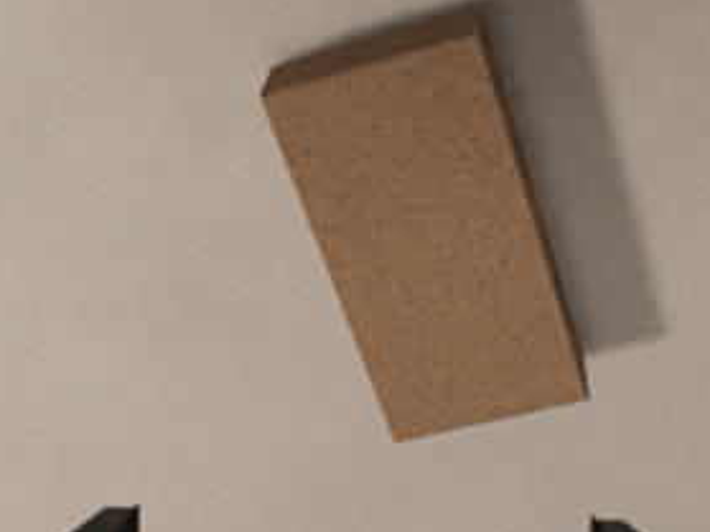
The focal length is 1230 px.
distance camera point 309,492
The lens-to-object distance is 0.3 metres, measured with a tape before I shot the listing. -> Using the given value, 0.3 metres.
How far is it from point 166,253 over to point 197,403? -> 0.04 metres
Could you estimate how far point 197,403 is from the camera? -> 0.29 metres from the camera.
